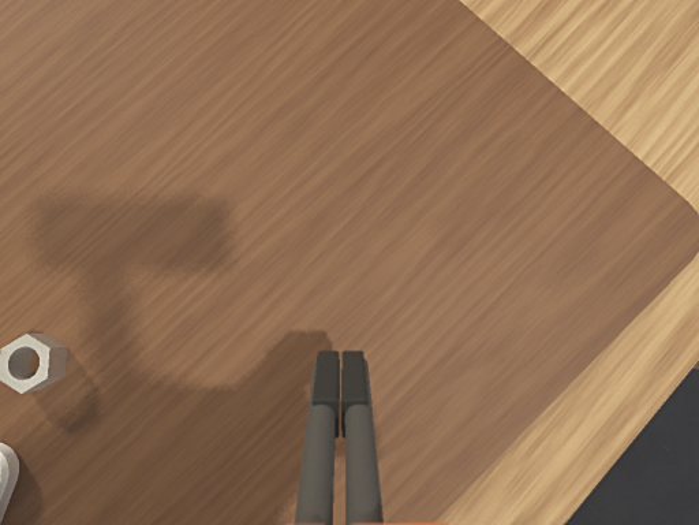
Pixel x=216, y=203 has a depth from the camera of 18.4 cm.
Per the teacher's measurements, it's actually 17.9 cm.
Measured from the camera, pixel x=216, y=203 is 17.9 cm away.
